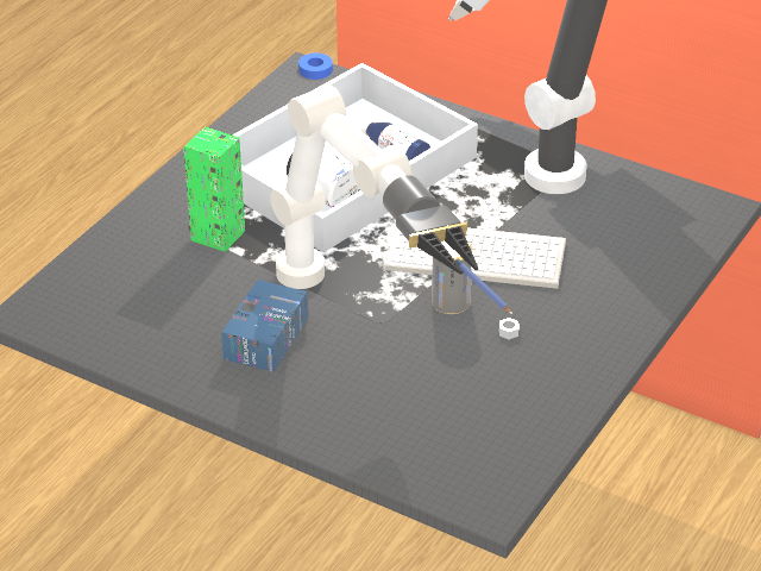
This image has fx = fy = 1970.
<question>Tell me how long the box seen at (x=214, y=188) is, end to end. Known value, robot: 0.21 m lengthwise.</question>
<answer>0.21 m</answer>
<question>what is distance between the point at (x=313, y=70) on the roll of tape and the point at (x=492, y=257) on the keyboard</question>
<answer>about 0.65 m</answer>
